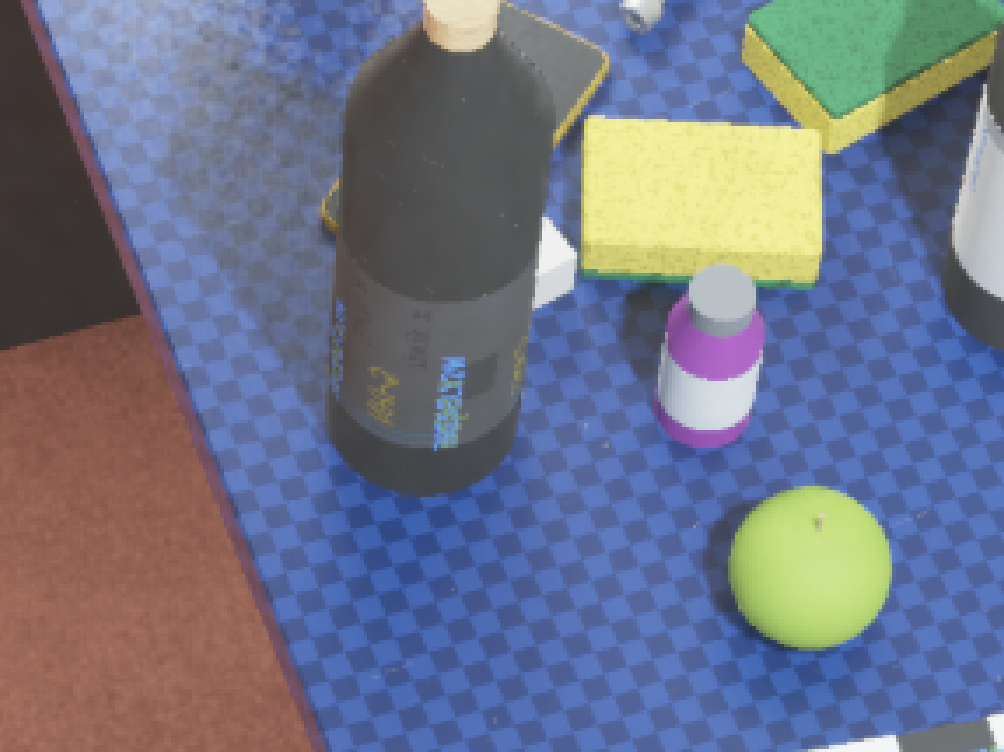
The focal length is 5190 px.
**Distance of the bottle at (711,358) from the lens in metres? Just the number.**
2.3

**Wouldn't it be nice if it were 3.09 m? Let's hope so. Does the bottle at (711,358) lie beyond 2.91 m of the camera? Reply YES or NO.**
NO

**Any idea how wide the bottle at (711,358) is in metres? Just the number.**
0.04

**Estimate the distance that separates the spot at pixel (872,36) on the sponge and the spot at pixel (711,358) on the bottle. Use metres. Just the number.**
0.23

